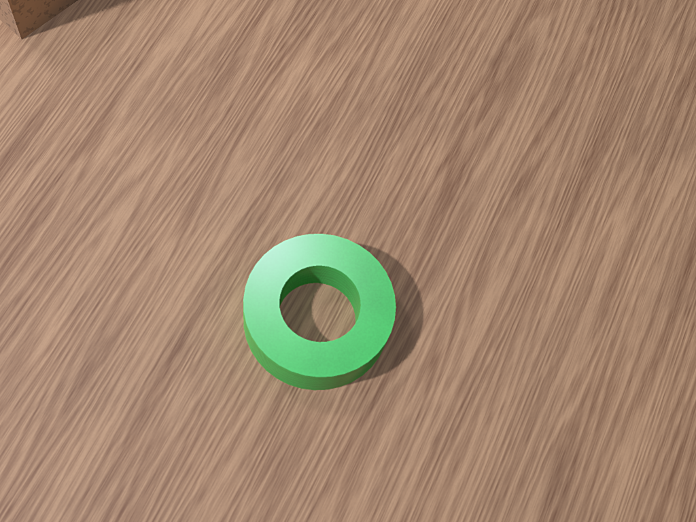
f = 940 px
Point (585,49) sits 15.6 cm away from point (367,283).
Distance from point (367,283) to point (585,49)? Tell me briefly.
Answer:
The 3D distance between point (585,49) and point (367,283) comes to 15.6 cm.
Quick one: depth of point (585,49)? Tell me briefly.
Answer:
The depth of point (585,49) is 40.7 cm.
